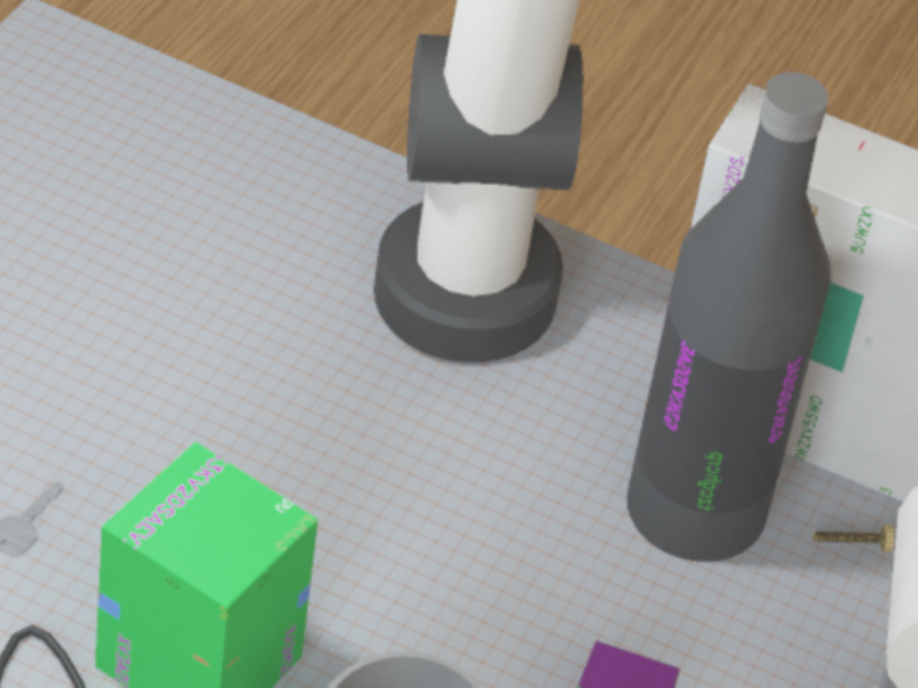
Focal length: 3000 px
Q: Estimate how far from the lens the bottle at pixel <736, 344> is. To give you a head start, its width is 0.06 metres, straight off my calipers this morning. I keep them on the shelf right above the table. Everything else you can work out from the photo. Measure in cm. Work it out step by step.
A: Actual span ≈ 6.0 cm (given)
Opposite edges: (670, 298), (816, 335)
Apparent span = √((816 − 670)² + (335 − 298)²) = 151 px
Distance = focal length × actual span ÷ apparent span = 3000 × 6.0 ÷ 151 = 119.2 cm
